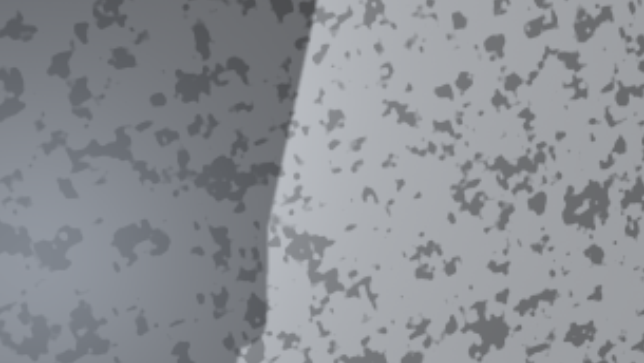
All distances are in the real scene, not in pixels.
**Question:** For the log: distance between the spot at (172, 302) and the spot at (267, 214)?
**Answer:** Around 38mm, point to point.

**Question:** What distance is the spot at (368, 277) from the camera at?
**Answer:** About 236mm.

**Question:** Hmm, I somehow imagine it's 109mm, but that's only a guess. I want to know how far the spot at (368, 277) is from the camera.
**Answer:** It's roughly 236mm from the lens.

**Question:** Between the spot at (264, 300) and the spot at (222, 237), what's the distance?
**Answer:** The distance is about 23mm.

